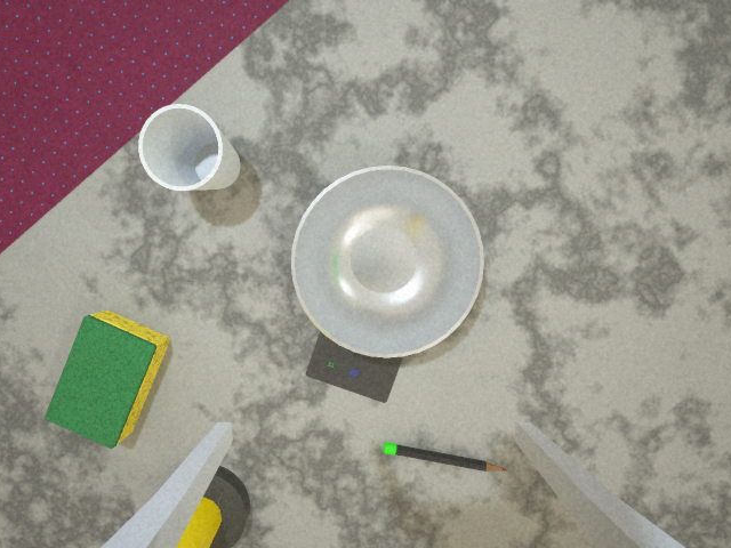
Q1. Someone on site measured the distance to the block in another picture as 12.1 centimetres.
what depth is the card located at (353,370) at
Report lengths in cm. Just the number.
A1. 42.4

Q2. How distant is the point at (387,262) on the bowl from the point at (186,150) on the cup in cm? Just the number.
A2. 21.2

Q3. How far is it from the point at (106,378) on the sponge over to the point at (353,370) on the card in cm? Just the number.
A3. 23.1

